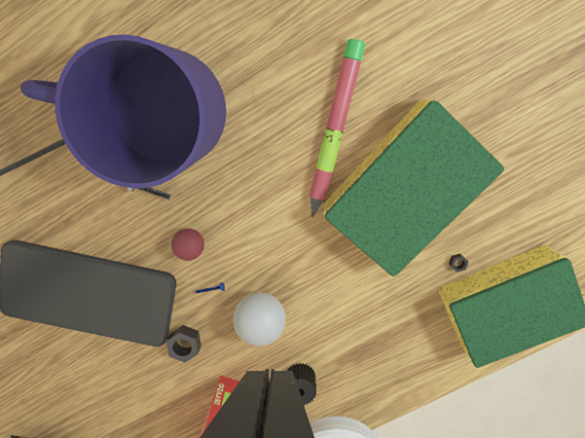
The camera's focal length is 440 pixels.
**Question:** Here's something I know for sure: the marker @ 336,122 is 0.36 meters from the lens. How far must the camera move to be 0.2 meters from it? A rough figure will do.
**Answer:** That comes to 0.16 meters.

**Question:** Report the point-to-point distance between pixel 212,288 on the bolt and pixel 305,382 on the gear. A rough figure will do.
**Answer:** Straight line: 0.12 meters.

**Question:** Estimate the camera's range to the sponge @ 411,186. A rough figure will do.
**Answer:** Depth: 0.35 meters.

